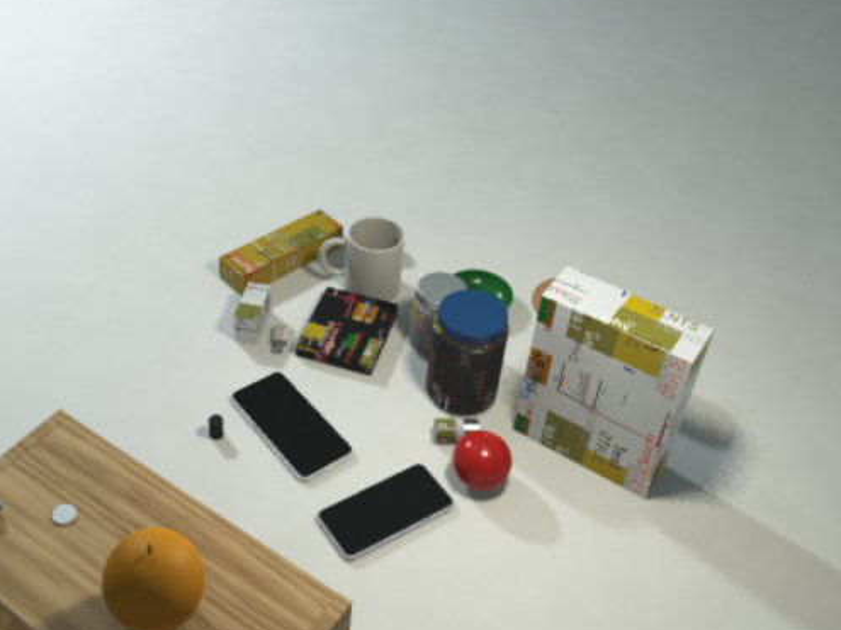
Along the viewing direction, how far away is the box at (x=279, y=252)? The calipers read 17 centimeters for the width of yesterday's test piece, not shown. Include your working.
True span ≈ 5.9 cm
Endpoints: (272, 233), (291, 271)
Apparent span = sqrt((291 - 272)^2 + (271 - 233)^2) = 42 px
Focal length ≈ 1020 px
Distance = focal length * true span / apparent span = 1020 * 5.9 / 42 = 143.3 cm
